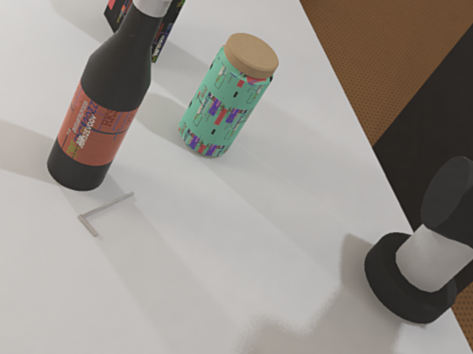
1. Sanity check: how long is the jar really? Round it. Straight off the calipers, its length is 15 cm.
15 cm.
